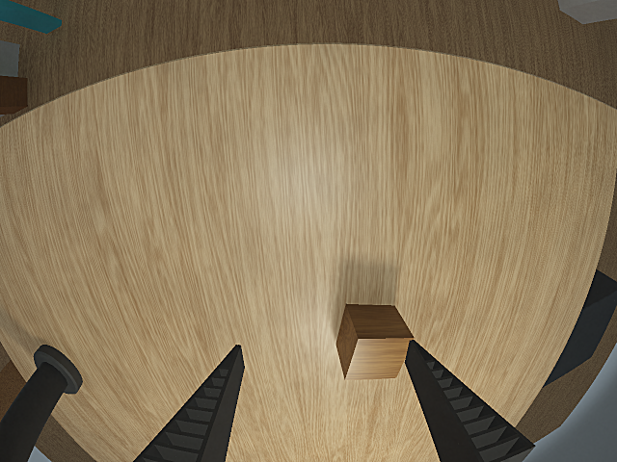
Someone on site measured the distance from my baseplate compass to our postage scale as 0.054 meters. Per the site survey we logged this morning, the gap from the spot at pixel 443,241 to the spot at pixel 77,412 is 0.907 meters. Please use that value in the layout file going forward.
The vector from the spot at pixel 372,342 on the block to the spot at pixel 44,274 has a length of 0.52 meters.
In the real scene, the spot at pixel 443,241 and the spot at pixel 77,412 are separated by 0.907 meters, point to point.
